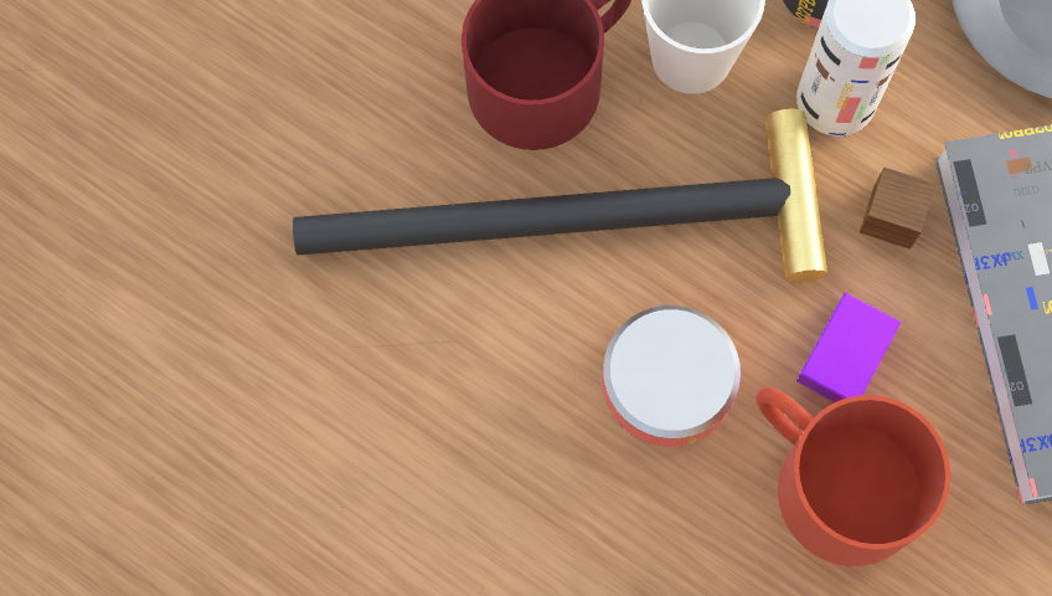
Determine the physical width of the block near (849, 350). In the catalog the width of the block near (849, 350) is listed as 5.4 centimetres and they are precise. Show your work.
True size = 5.4 cm, as given
There's nothing to calculate: the width is 5.4 cm.
